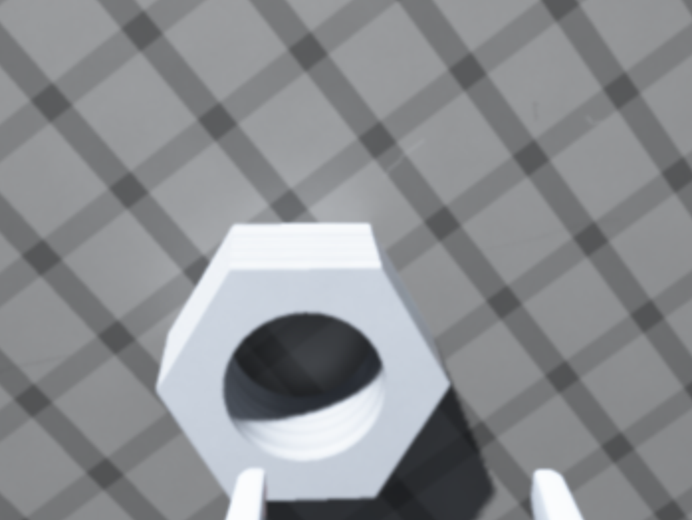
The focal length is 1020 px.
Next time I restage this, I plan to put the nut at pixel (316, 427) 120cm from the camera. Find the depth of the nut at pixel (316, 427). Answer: 17.1cm
